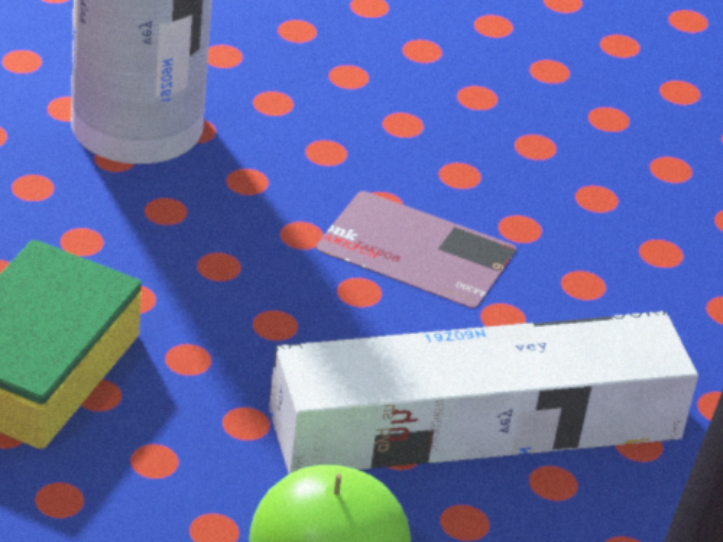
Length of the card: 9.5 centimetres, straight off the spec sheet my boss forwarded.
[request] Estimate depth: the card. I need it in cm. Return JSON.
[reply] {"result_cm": 130.5}
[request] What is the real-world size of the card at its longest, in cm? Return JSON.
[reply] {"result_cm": 9.5}
